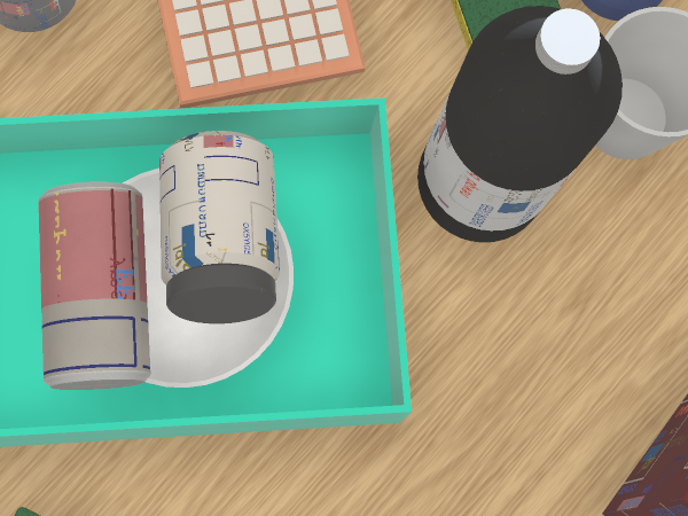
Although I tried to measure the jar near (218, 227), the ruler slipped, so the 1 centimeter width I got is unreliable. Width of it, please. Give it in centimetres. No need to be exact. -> About 7 centimeters.
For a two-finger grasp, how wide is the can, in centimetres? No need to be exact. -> Probably around 6 centimeters.
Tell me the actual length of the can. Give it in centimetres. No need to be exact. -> 13 centimeters.
